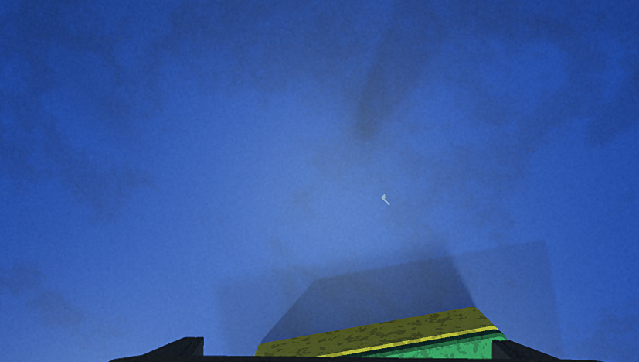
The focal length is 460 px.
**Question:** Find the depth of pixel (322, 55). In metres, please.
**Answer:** 0.2

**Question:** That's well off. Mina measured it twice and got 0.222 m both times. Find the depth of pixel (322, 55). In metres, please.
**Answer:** 0.222

